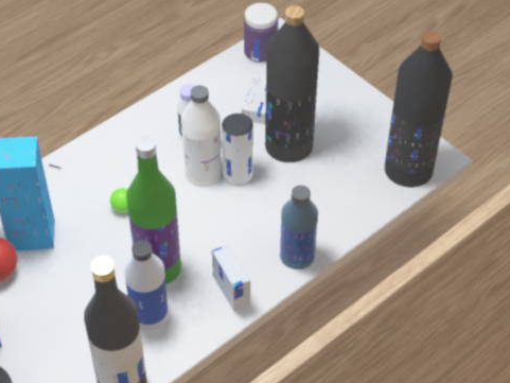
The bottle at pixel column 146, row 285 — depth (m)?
1.66
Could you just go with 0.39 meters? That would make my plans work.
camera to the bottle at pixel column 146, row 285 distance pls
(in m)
1.66
